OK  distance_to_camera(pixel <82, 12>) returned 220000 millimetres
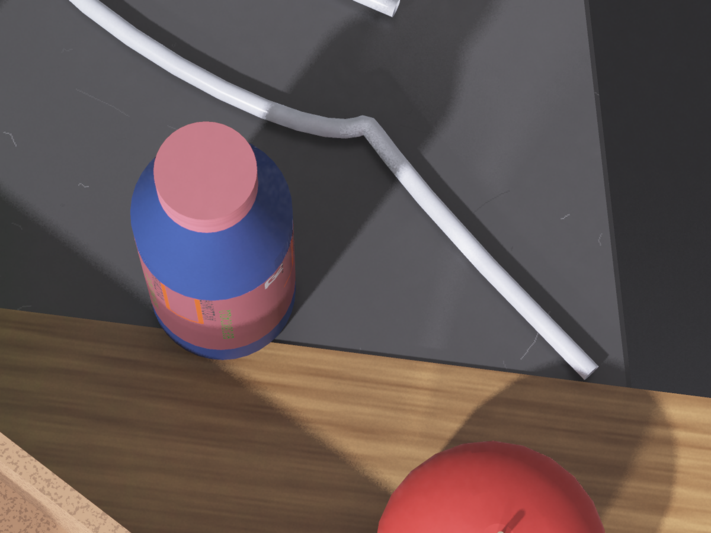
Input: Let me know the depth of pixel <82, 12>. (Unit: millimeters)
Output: 220000 millimetres can't be right. It looks like about 845 millimetres.
